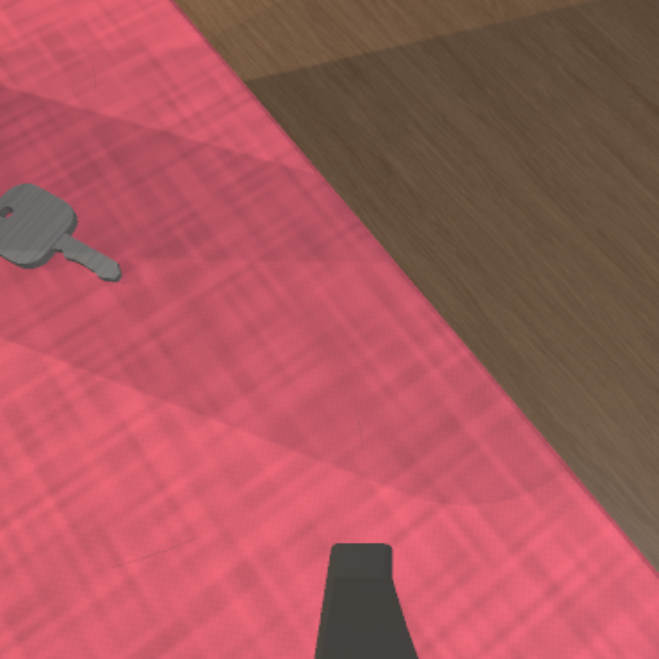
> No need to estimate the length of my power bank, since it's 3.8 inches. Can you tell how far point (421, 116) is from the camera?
Around 46.1 inches
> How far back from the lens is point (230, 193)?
Around 8.4 inches
